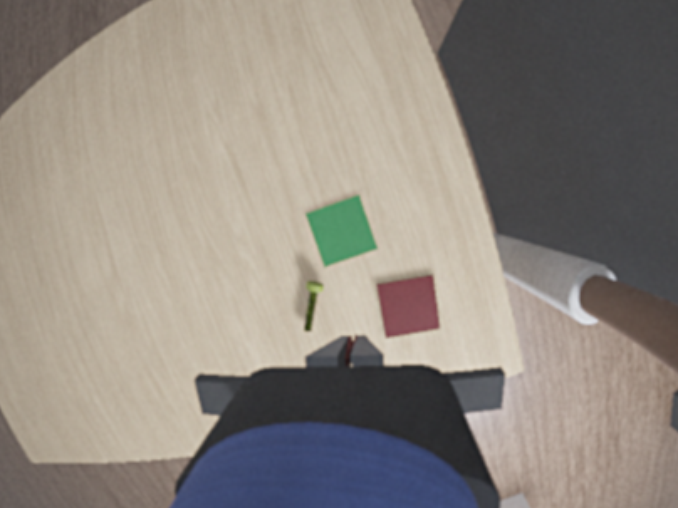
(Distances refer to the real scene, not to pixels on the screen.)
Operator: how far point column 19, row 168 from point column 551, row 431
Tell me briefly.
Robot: Point column 19, row 168 and point column 551, row 431 are 199.8cm apart.
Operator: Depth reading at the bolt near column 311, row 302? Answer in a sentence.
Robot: The depth at the bolt near column 311, row 302 is 47cm.
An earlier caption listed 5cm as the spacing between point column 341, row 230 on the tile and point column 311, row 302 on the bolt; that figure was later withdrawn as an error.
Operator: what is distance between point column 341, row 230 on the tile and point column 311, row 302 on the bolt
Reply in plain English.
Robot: Straight-line distance, point column 341, row 230 on the tile to point column 311, row 302 on the bolt: 10.1cm.
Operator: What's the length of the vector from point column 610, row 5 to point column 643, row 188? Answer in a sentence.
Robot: The straight-line distance between point column 610, row 5 and point column 643, row 188 is 27cm.
